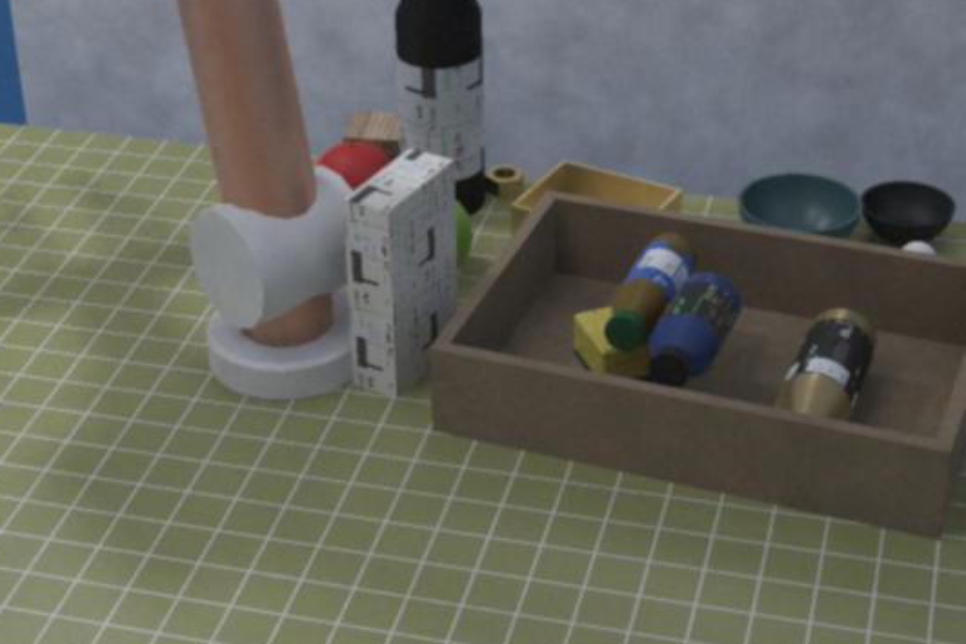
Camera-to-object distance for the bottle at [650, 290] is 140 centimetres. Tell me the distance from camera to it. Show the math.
Depth ≈ 140.0 cm, as given
Answer: 140.0 cm
